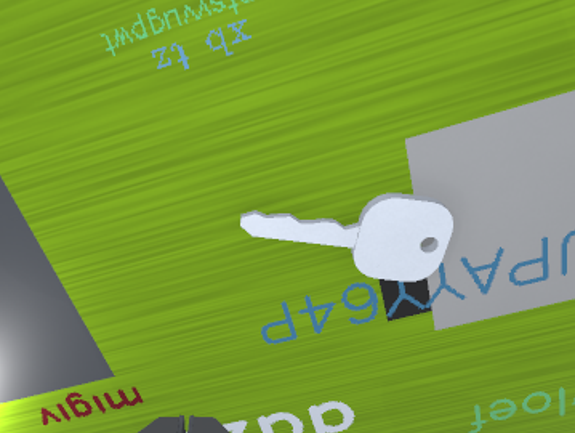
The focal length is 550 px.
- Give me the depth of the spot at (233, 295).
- 13.1 centimetres
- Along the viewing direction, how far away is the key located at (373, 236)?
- 12.3 centimetres
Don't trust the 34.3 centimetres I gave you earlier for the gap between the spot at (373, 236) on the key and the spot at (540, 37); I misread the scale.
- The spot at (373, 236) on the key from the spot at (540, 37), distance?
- 4.9 centimetres
